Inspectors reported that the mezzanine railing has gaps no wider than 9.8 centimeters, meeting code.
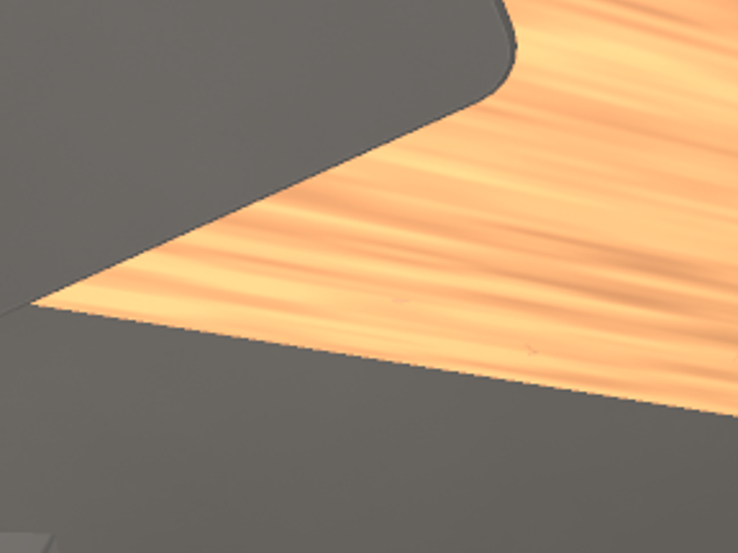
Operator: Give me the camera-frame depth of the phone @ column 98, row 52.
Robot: The depth is 16 centimeters.
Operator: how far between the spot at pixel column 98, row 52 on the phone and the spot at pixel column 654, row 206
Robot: Around 11 centimeters, point to point.
